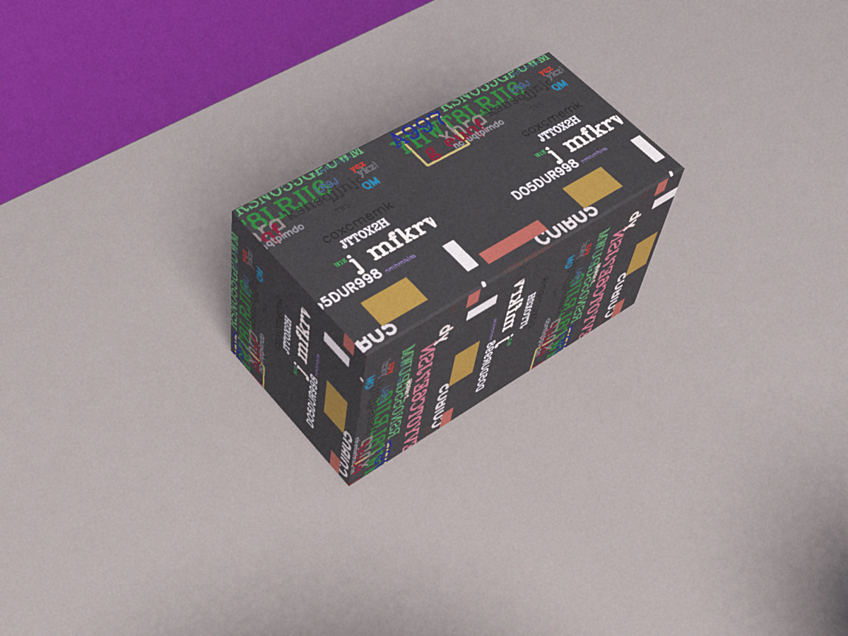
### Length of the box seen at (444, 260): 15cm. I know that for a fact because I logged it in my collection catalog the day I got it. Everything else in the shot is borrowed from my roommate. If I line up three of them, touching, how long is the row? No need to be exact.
45cm

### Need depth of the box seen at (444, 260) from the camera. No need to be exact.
approx. 41cm

